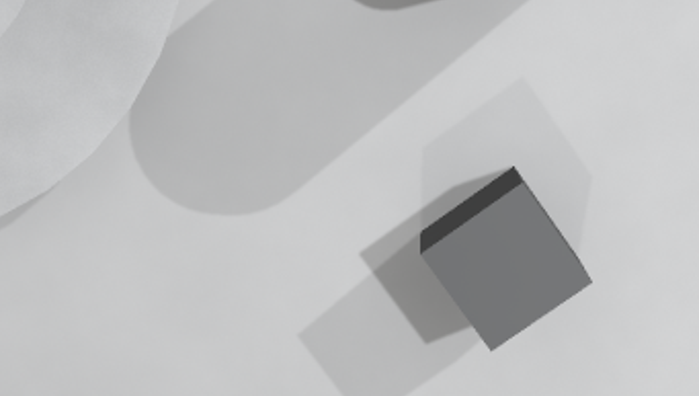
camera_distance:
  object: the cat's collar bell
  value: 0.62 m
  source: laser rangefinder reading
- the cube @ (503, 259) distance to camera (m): 0.42
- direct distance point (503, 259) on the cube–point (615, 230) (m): 0.062
